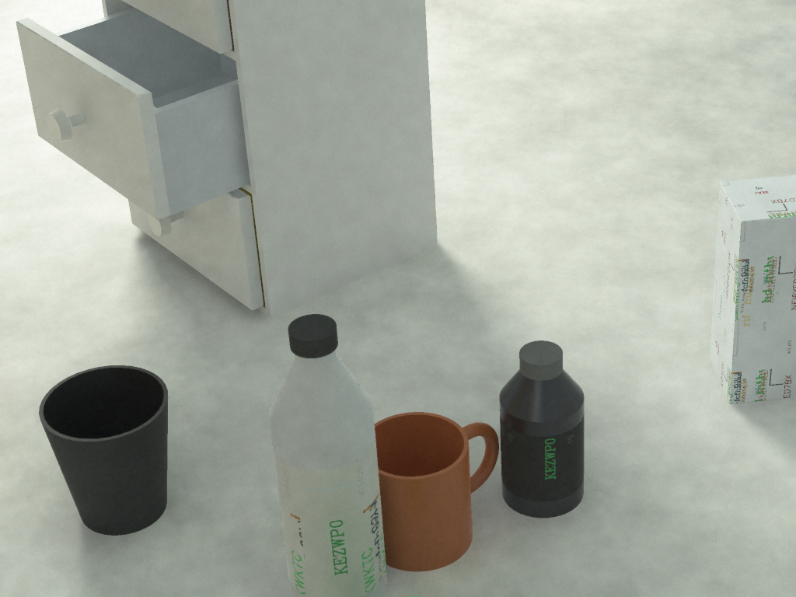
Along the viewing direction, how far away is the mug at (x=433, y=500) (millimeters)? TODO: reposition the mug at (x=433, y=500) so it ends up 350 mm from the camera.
1092
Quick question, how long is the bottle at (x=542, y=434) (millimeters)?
131
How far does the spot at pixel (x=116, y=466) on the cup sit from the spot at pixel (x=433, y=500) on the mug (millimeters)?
223
